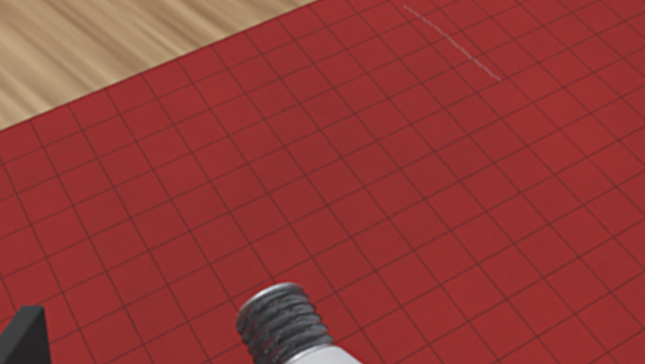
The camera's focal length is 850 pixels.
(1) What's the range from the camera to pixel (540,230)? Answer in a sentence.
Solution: That's 17.2 centimetres.
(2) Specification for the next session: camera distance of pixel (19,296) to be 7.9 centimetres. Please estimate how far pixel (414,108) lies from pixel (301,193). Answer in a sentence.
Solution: The distance is about 3.4 centimetres.
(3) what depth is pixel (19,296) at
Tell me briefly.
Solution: Estimated at 16.3 centimetres.
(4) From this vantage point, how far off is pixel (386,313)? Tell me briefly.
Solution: Looks like 16.1 centimetres.
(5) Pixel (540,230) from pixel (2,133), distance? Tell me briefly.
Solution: Roughly 11.8 centimetres.
